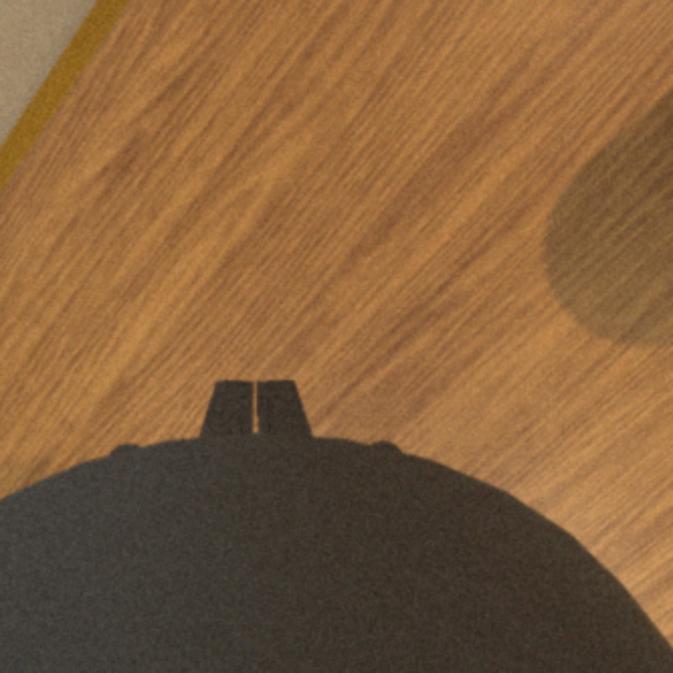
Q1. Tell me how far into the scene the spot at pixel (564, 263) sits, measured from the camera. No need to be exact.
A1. 29 cm, roughly.

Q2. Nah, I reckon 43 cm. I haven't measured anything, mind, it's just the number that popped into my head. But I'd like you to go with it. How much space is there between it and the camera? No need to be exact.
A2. Approximately 29 cm.

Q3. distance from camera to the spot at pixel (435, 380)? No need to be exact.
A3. Depth: 31 cm.

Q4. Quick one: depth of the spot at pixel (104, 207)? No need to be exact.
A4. Estimated at 29 cm.

